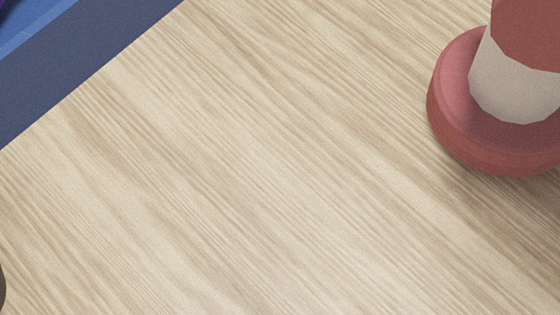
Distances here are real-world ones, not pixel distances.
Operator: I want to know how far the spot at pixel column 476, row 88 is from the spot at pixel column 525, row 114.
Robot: 1.4 in
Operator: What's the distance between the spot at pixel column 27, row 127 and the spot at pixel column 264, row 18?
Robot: 7.4 in
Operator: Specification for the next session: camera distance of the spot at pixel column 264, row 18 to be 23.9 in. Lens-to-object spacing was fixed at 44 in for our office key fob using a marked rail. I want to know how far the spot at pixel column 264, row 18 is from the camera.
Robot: 23.5 in
